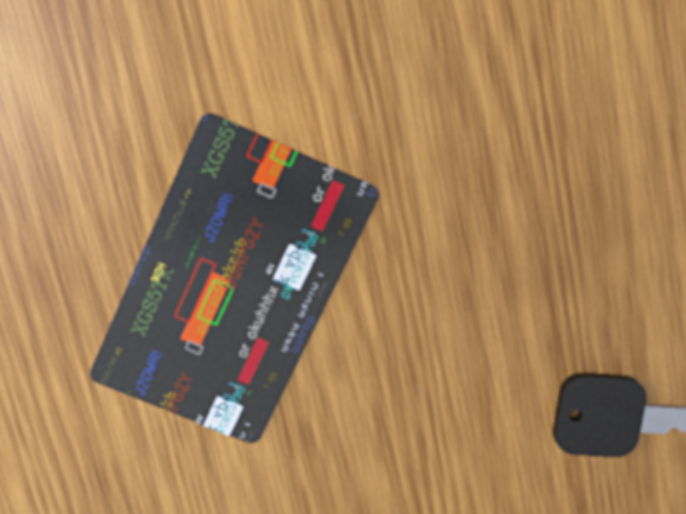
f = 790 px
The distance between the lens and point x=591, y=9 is 21cm.
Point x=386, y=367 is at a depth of 24cm.
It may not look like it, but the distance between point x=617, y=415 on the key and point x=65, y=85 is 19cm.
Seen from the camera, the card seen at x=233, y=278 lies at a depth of 23cm.
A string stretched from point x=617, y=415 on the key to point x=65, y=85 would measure 19cm.
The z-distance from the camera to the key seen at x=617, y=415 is 25cm.
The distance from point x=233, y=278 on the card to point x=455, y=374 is 7cm.
